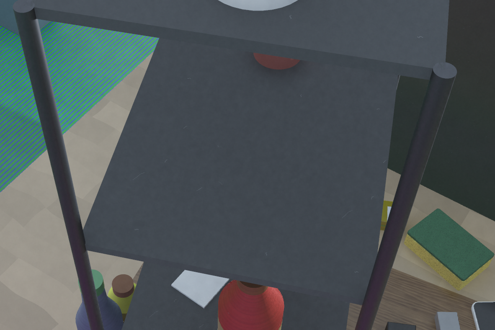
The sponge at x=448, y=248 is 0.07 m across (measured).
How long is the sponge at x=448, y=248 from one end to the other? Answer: 0.1 m
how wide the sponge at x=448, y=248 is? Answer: 0.07 m
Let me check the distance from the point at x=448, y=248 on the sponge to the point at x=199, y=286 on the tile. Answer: 0.42 m
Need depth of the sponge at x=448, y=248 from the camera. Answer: 1.07 m
